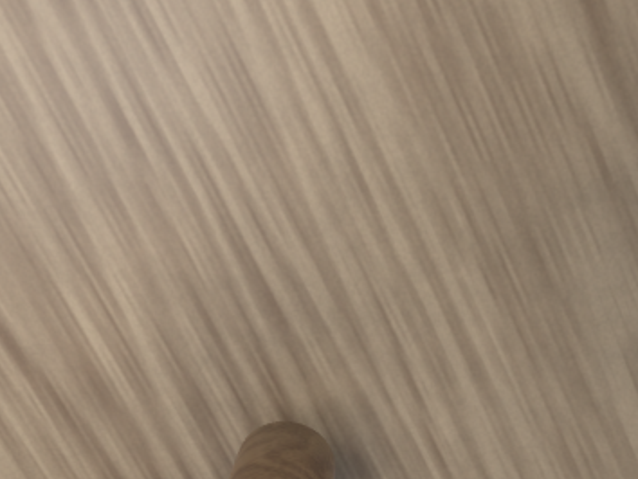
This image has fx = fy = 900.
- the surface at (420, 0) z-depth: 160 millimetres.
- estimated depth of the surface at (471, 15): 160 millimetres.
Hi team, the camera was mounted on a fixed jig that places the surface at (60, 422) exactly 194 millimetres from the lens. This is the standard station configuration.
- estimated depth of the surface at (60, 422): 194 millimetres.
